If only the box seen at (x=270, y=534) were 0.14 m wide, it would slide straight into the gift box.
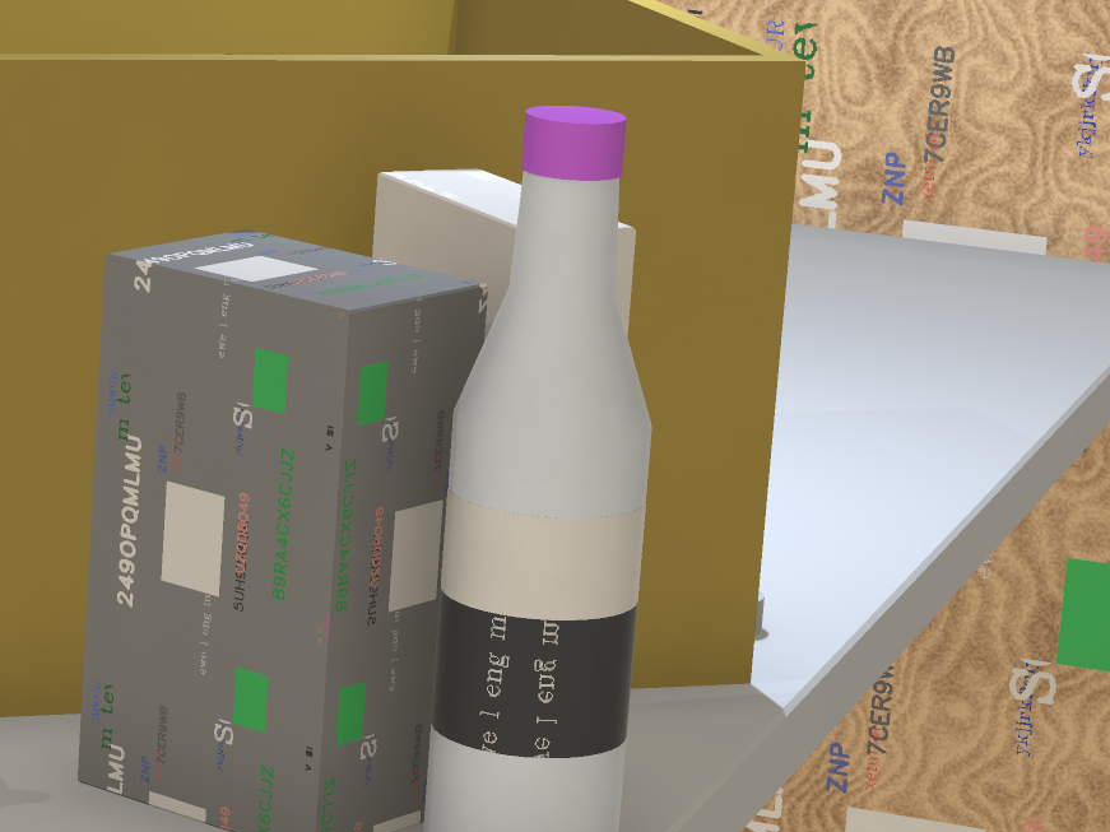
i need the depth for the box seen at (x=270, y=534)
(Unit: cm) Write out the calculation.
Real size ≈ 11.1 cm
Endpoints: (91, 520), (441, 564)
Size in pixels = √((441 - 91)² + (564 - 520)²) = 353 px
Focal length ≈ 4750 px
Distance from the camera = focal length × real size / size in pixels = 4750 × 11.1 / 353 = 149.4 cm
